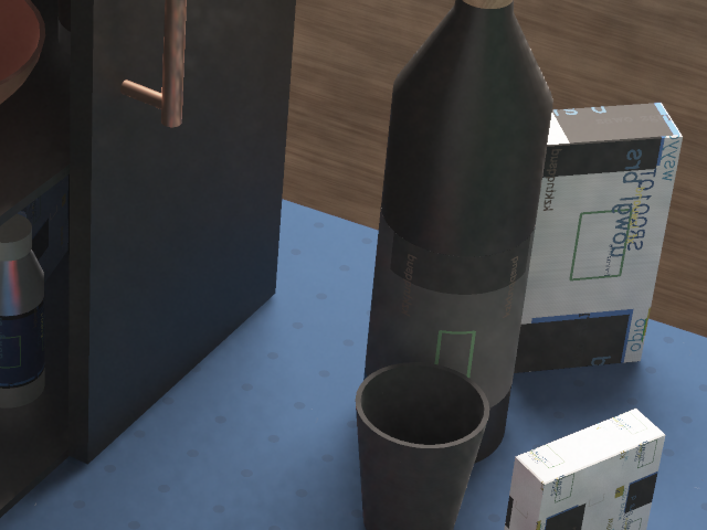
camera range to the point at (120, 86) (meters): 1.24
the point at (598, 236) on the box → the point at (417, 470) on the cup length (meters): 0.22
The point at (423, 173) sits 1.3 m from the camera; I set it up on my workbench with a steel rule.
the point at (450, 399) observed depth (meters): 1.36
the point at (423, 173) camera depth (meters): 1.3
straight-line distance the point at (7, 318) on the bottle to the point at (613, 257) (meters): 0.37
